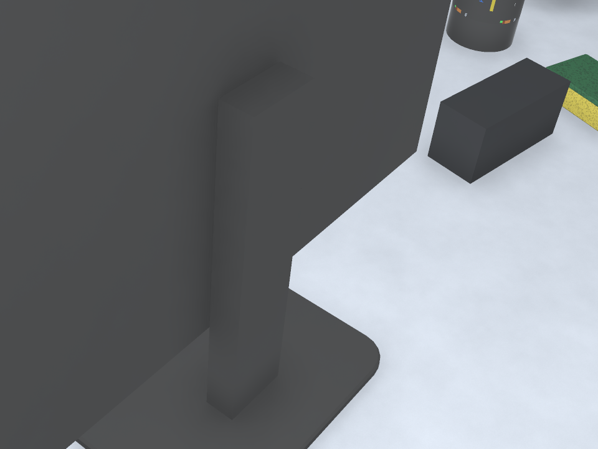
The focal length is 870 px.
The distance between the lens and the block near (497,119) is 87 cm.
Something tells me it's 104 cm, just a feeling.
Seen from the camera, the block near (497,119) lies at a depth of 87 cm.
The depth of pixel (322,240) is 81 cm.
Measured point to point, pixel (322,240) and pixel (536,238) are 21 cm apart.
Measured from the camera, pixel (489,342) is 74 cm away.
